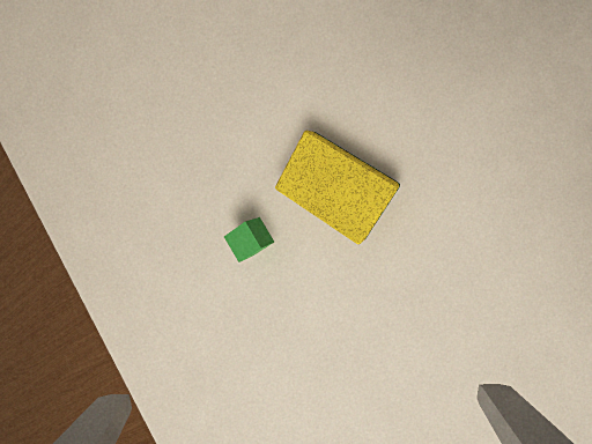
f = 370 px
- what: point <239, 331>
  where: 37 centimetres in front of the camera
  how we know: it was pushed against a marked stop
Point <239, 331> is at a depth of 37 centimetres.
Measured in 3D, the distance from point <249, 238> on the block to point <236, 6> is 20 centimetres.
